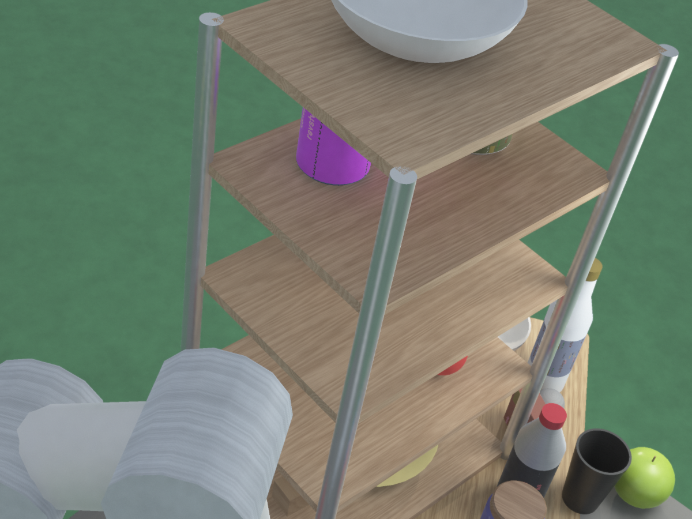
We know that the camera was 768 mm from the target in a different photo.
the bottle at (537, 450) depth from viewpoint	1308 mm
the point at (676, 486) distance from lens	2428 mm
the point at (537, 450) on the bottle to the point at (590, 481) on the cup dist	103 mm
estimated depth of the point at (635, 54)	1022 mm
